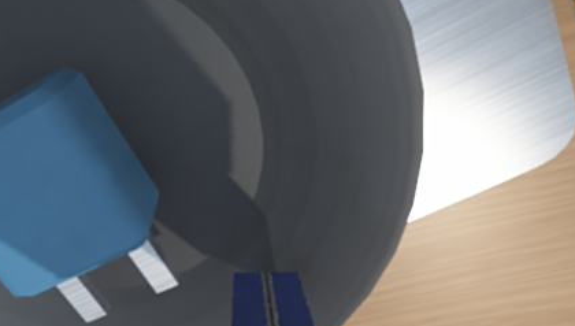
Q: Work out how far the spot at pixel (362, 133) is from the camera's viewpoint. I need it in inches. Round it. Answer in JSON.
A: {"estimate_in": 4}
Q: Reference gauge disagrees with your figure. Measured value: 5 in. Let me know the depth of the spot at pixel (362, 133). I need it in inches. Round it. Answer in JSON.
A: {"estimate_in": 5}
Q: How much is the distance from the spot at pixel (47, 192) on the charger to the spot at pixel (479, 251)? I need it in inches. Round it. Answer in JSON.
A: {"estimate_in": 5}
